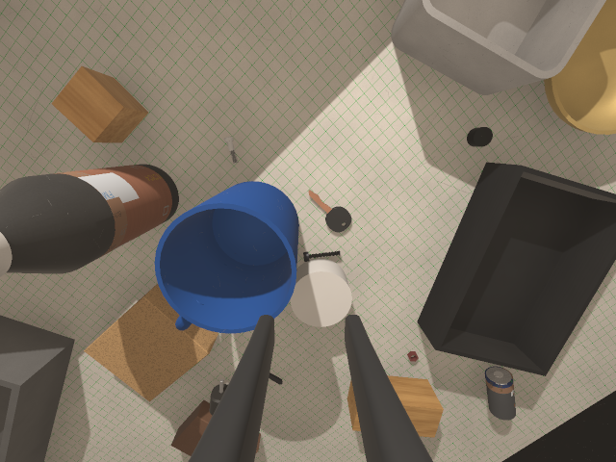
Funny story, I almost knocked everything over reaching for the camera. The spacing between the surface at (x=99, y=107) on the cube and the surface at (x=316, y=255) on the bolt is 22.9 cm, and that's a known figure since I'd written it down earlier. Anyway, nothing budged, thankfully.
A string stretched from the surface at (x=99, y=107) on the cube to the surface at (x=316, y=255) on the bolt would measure 22.9 cm.
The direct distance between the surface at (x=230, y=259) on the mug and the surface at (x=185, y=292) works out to 9.5 cm.
